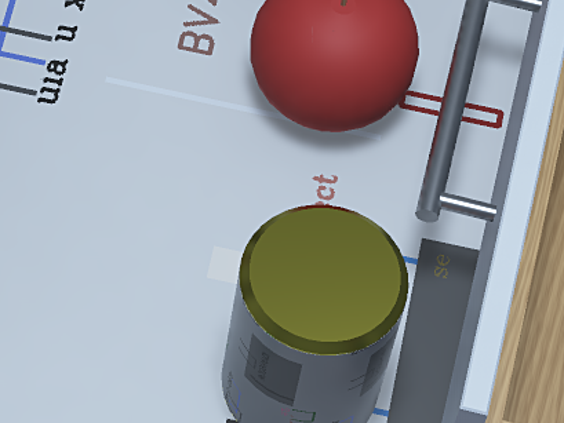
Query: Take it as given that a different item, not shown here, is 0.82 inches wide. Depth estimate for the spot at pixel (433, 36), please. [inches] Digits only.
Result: 52.6
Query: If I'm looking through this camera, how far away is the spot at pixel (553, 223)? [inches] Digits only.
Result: 50.2
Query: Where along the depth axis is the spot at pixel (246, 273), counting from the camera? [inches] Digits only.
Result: 44.7
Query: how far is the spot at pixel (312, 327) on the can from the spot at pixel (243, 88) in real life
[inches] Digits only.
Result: 8.7
